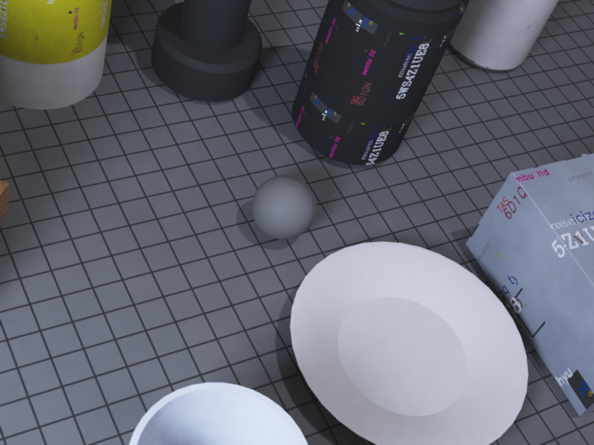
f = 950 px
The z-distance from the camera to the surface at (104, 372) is 51.2 cm.
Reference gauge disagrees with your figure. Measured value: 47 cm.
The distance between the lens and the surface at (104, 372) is 47 cm.
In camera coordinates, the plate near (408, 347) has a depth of 52 cm.
